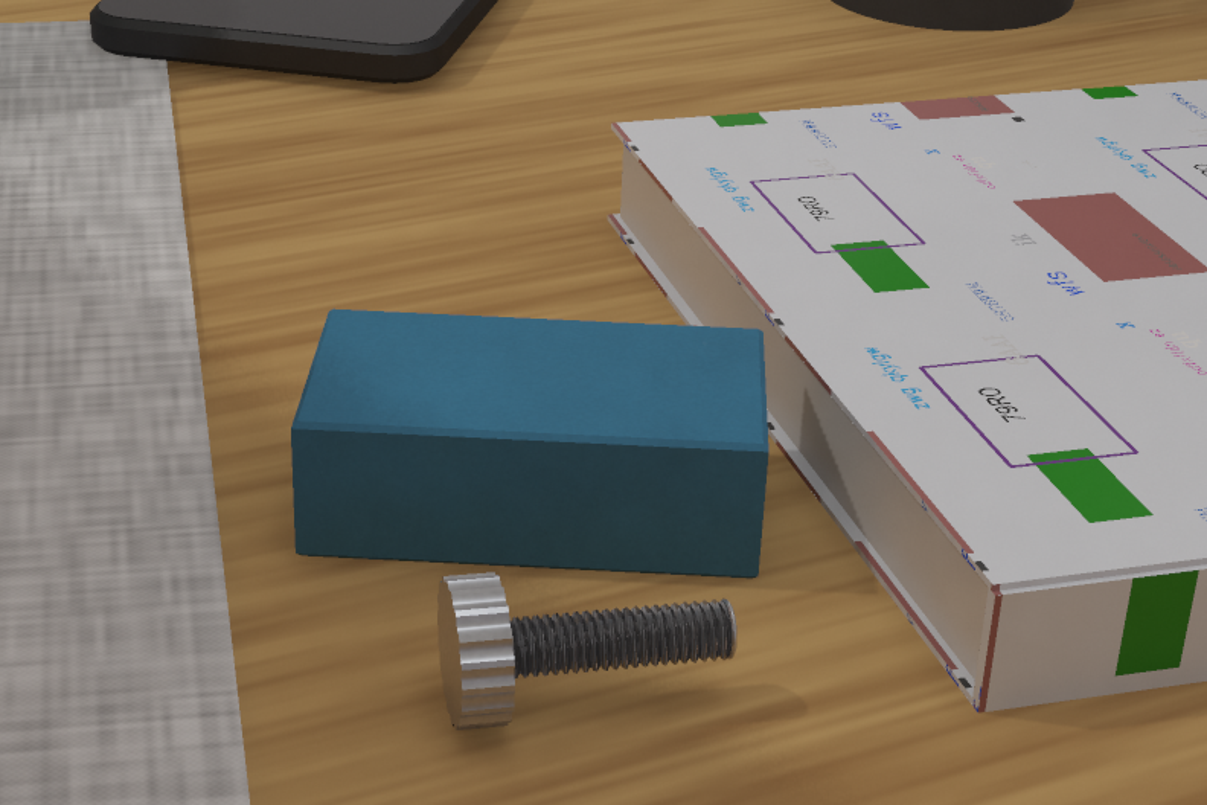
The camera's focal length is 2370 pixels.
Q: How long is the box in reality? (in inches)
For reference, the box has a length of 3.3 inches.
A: 3.3 inches.
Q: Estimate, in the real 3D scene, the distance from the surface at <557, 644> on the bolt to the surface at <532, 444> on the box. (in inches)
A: 2 inches.
